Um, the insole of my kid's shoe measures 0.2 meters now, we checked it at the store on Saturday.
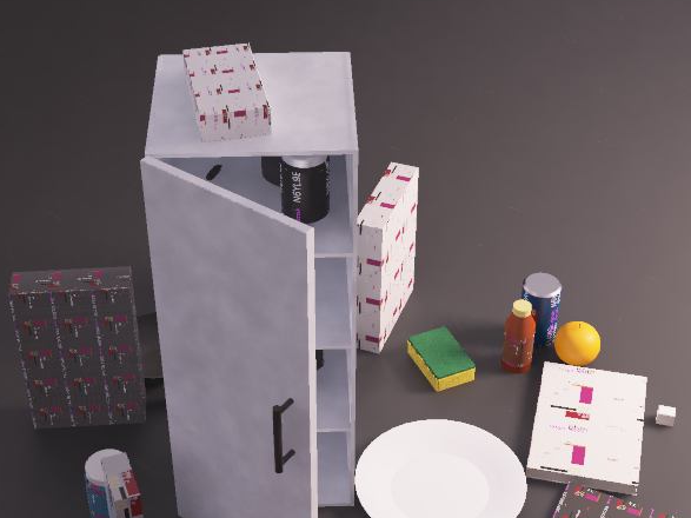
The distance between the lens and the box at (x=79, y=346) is 2.1 meters.
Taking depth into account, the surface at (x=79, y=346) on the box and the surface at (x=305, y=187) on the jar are 0.5 meters apart.
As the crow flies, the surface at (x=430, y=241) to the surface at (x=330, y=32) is 0.8 meters.
